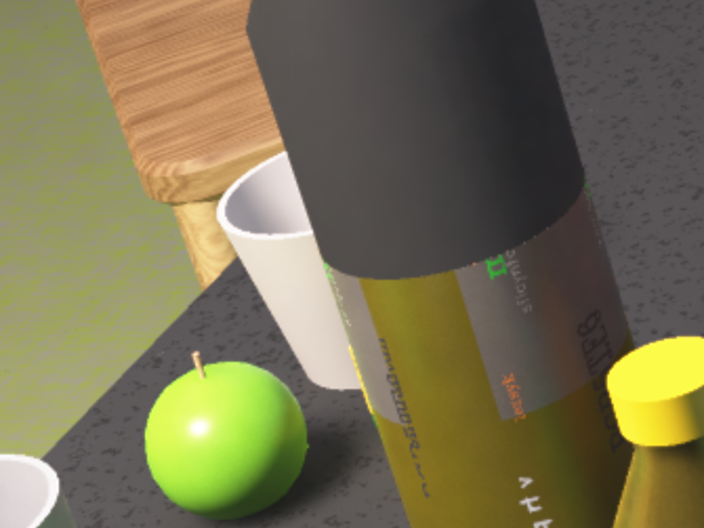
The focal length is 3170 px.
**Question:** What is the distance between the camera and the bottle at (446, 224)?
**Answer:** 96.2 cm

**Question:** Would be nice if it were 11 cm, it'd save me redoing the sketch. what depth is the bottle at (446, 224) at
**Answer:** 96.2 cm

